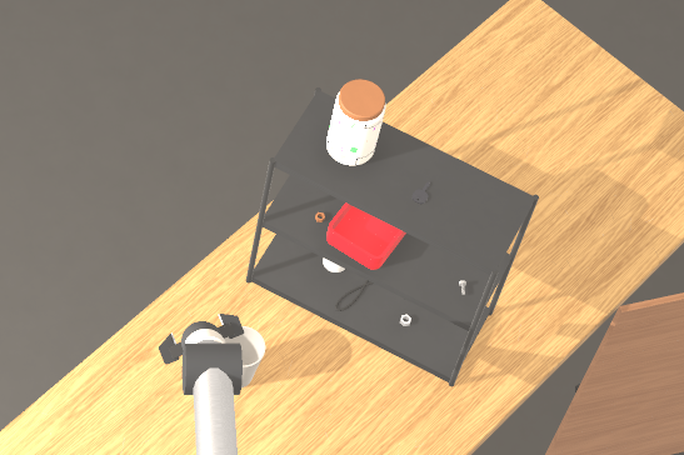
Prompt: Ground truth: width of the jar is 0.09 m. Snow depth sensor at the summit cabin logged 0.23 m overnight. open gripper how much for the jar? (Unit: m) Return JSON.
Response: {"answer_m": 0.09}

